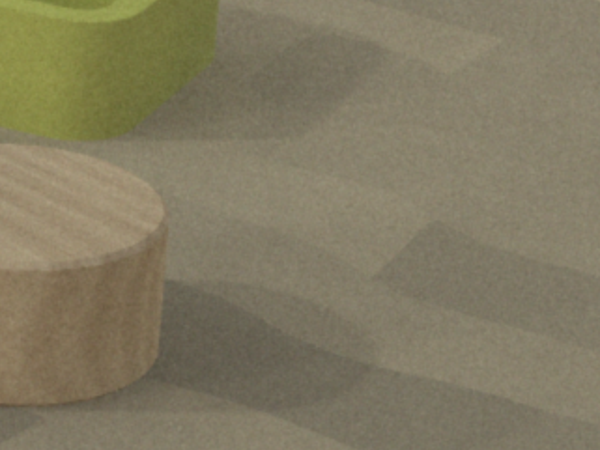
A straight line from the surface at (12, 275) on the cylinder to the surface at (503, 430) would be 10 centimeters long.
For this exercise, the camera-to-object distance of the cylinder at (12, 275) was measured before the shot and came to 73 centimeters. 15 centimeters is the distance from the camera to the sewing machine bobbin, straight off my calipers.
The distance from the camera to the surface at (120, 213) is 75 centimeters.
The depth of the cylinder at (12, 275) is 73 centimeters.
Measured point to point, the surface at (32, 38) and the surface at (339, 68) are 9 centimeters apart.
